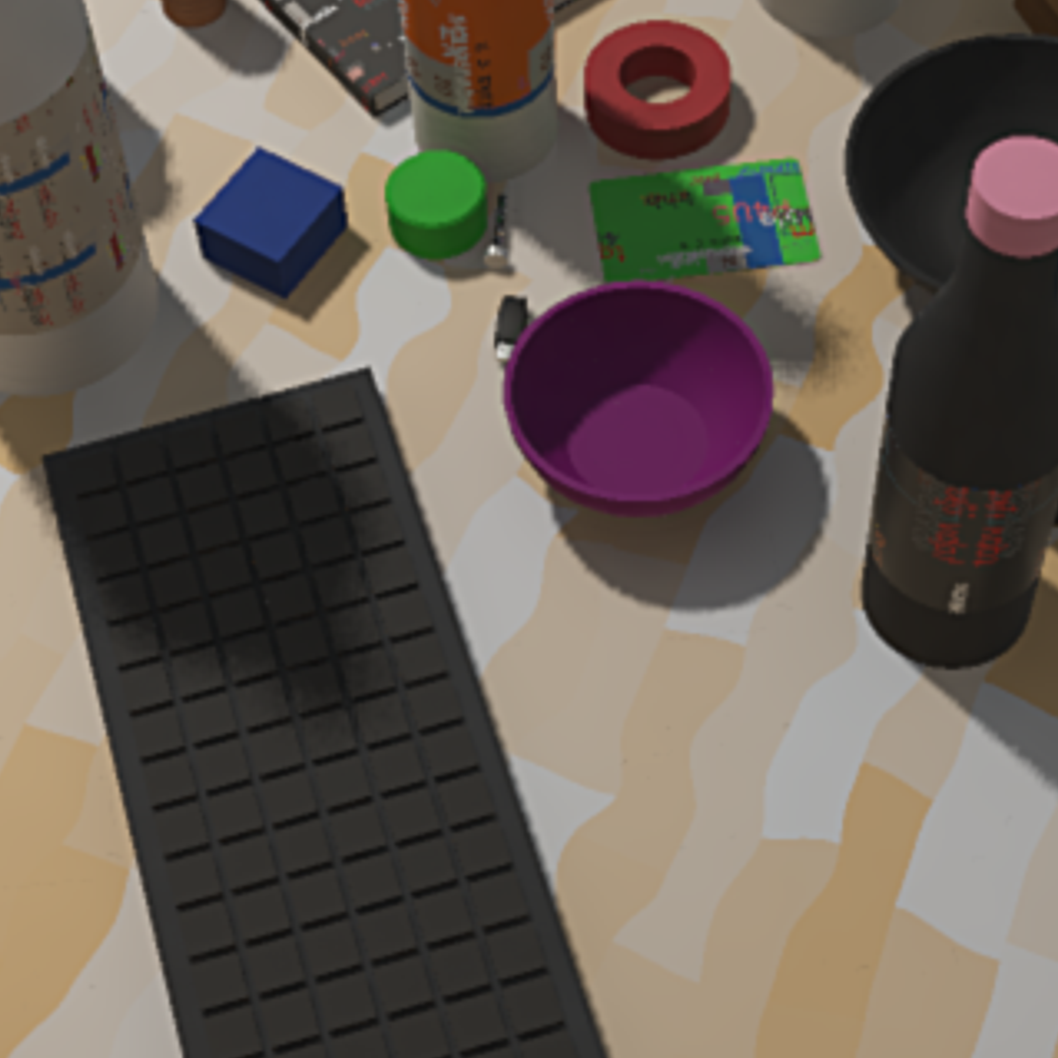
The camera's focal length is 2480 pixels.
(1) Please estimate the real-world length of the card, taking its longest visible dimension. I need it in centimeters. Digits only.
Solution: 8.5
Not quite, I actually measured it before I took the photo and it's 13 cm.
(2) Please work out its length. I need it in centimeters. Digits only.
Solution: 13
